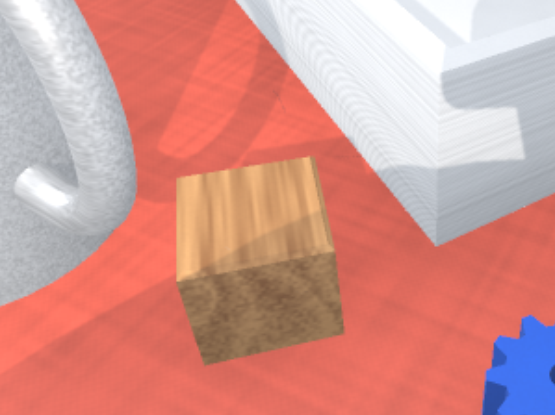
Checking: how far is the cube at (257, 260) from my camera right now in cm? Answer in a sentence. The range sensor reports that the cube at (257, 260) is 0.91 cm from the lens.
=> I think there's been a mix-up: it looks like 14.6 cm, not 0.91 cm.
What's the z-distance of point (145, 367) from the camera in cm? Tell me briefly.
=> Estimated at 16.9 cm.
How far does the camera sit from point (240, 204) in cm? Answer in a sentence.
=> The depth is 15.7 cm.
